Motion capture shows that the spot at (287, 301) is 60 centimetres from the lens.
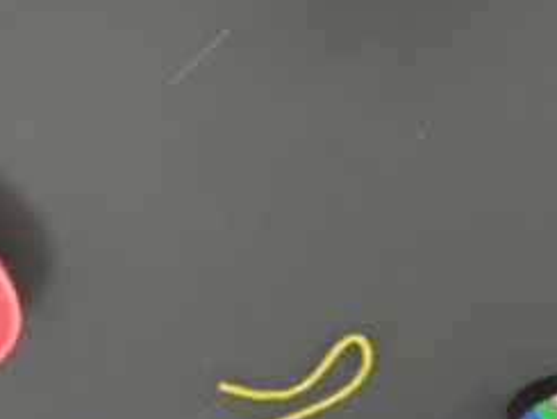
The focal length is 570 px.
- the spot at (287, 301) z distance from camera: 60 centimetres
